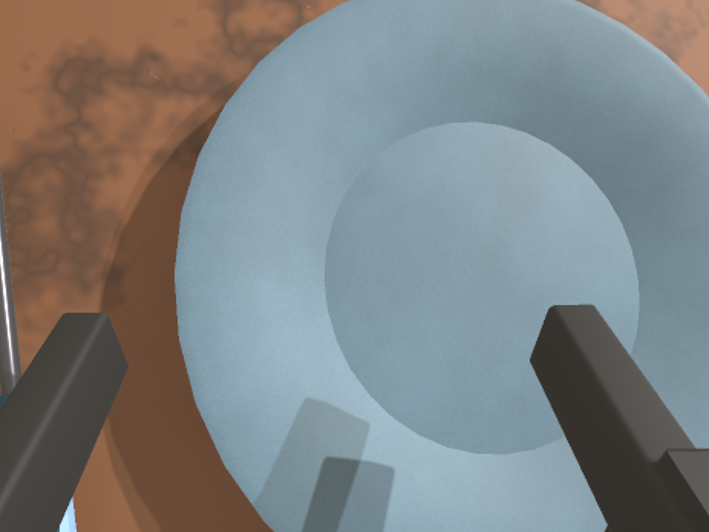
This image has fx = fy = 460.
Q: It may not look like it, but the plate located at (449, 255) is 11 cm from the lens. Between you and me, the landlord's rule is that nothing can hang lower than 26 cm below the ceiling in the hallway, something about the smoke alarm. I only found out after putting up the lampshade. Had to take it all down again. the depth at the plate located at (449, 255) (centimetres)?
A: 11 cm.
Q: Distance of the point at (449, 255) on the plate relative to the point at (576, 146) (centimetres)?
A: Around 4.5 cm.
